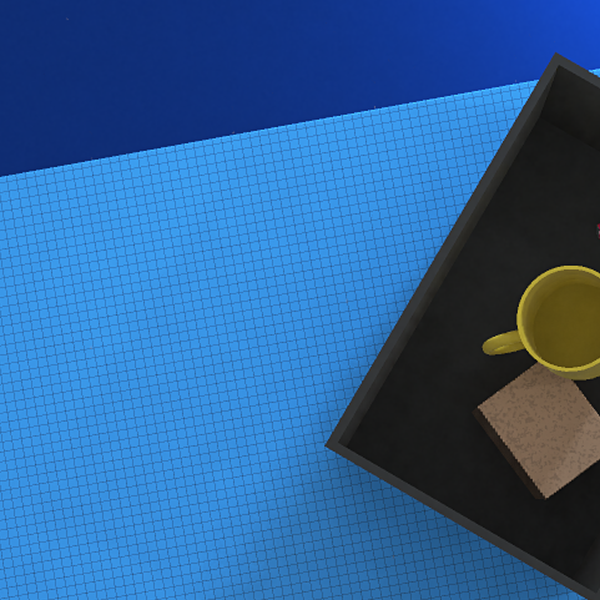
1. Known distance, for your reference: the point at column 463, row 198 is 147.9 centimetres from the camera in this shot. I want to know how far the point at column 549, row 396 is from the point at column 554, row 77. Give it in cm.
29.8
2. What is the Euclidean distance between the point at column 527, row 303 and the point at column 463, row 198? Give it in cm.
23.4
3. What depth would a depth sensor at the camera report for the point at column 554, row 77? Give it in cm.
133.9
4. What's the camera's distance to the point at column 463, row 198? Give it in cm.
147.9
